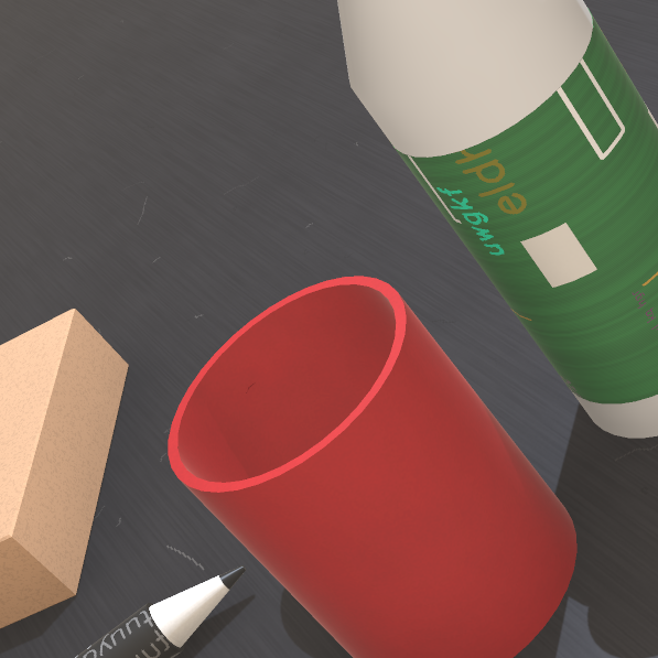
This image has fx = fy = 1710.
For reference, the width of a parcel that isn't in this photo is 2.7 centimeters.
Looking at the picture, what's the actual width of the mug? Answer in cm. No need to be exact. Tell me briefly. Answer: I'd say 7 centimeters.
